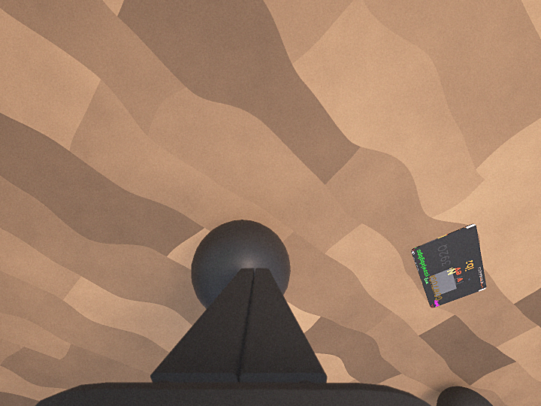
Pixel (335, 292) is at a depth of 22.9 cm.
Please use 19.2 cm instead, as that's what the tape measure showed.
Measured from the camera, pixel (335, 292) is 19.2 cm away.
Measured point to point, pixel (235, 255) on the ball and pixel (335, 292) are 11.2 cm apart.
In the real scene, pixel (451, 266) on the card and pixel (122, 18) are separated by 25.3 cm, point to point.
